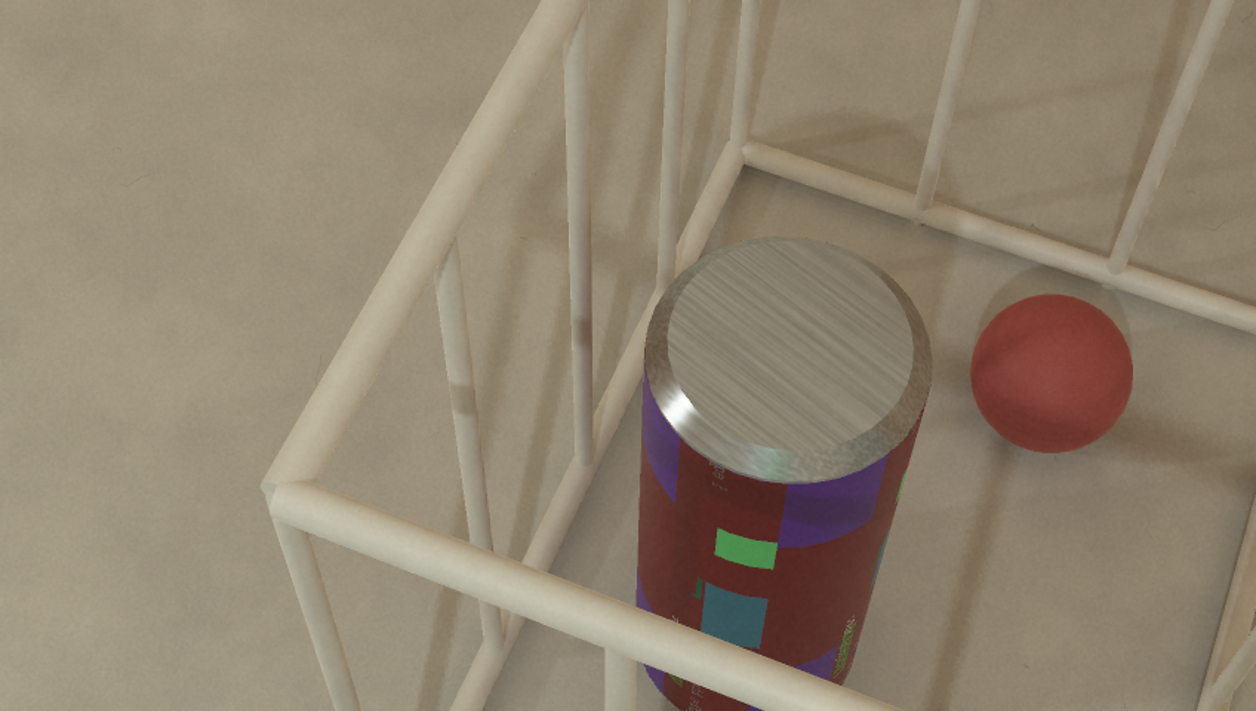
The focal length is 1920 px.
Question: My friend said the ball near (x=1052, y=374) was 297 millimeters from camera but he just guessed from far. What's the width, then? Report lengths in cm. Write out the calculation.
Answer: Distance ~ 47.2 cm
Edges: (970, 374), (1132, 374)
Size in the image = 1132 - 970 = 162 px
True size = distance * size in the image / focal length = 47.2 * 162 / 1920 = 4.0 cm
